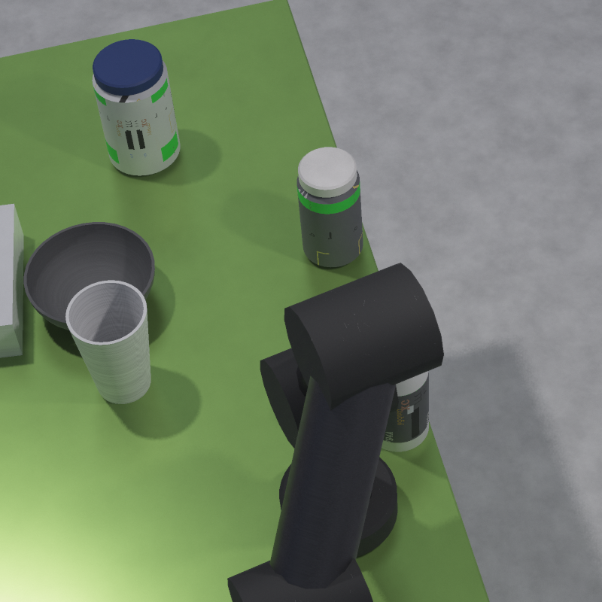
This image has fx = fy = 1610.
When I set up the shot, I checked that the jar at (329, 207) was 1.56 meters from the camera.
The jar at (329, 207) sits 1.56 meters from the camera.
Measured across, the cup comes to 0.07 meters.
